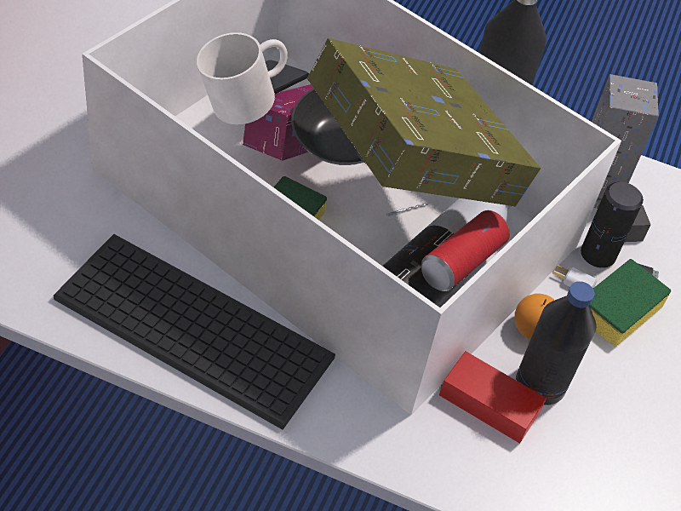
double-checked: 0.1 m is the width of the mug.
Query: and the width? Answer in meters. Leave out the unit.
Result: 0.1
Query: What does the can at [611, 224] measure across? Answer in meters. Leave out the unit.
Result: 0.05
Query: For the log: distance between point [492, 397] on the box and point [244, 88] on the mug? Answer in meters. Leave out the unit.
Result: 0.52
